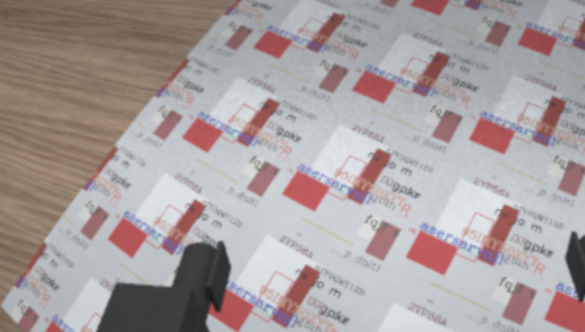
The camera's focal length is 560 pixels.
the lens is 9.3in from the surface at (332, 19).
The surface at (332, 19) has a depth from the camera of 9.3in.
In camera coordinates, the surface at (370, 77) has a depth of 8.6in.
